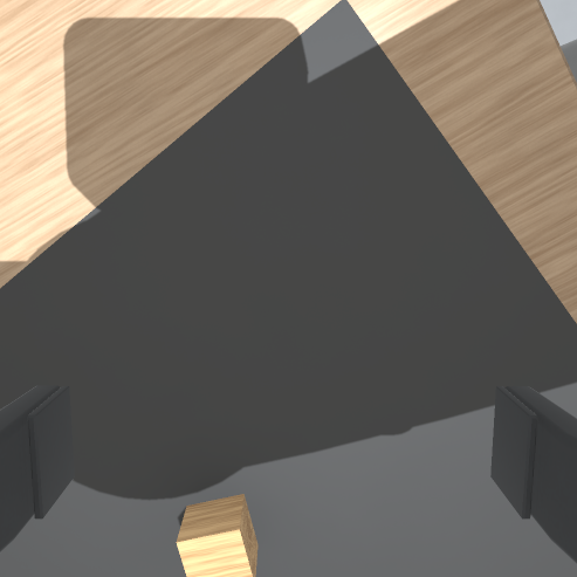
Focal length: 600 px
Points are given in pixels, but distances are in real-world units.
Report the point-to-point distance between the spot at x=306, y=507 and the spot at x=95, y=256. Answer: Approx. 15.1 cm
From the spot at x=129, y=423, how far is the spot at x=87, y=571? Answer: Approx. 8.2 cm
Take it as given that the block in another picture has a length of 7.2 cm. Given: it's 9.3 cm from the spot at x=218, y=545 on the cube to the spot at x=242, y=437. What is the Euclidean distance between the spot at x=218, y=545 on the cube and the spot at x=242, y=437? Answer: 9.3 cm
